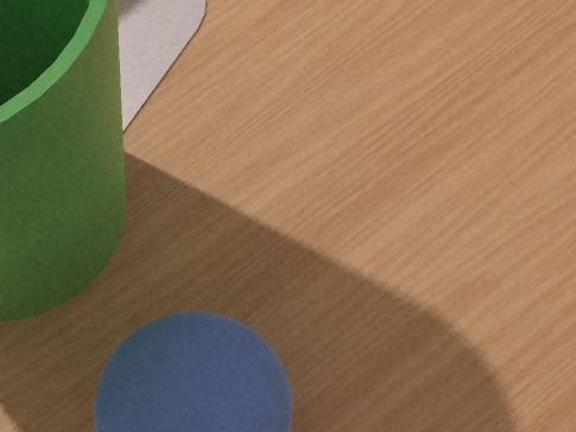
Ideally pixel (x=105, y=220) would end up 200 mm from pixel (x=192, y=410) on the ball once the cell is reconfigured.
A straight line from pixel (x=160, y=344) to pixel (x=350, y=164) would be 85 mm long.
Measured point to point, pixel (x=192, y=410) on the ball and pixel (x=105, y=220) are 58 mm apart.
